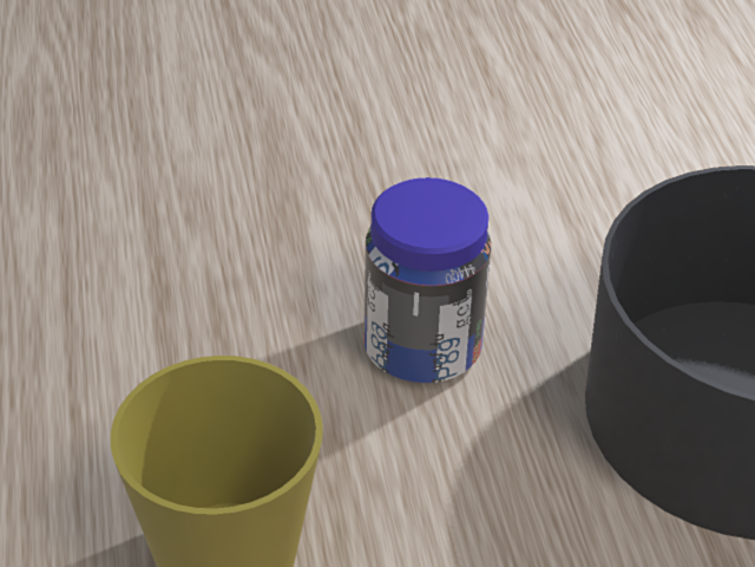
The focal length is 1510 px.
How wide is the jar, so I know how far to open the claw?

6.2 centimeters

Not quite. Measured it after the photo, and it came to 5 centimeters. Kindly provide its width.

5 centimeters

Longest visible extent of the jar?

8.5 centimeters

